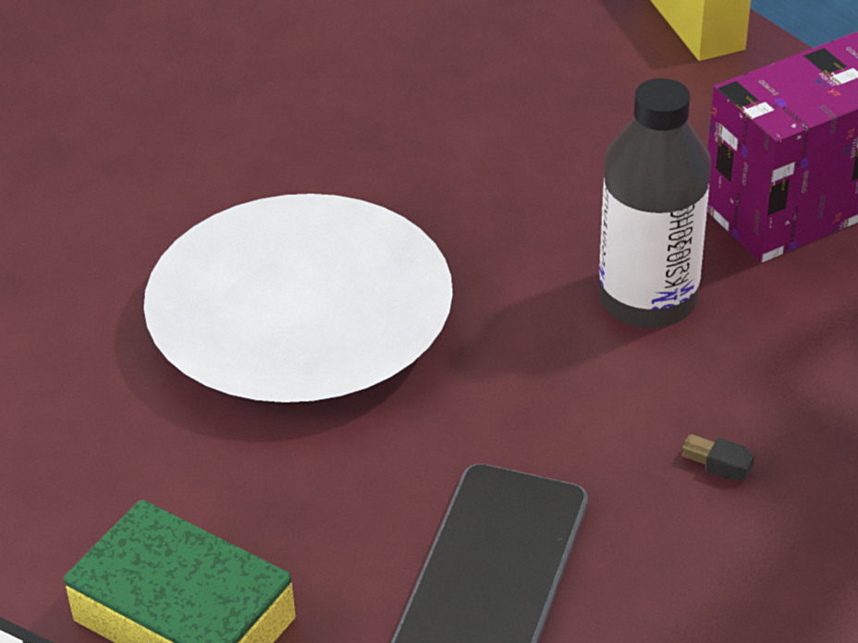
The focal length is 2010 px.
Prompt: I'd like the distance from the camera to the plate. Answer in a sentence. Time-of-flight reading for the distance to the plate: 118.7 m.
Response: 118.7 m can't be right. It looks like about 118.7 cm.

